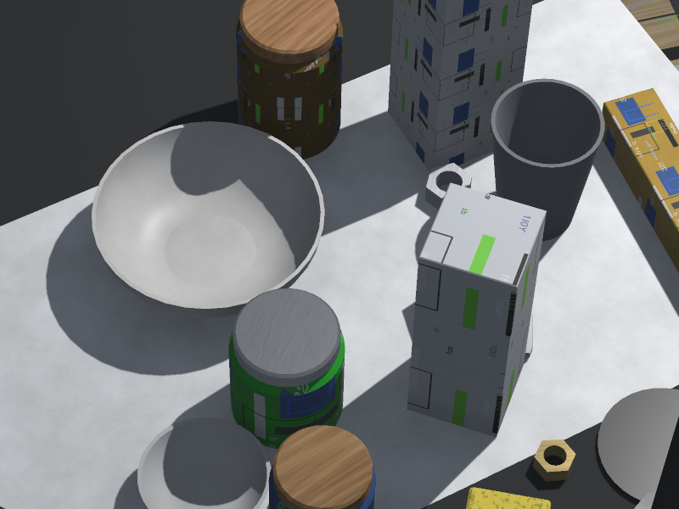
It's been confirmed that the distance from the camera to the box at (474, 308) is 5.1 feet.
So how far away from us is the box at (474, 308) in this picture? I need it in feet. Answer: 5.1
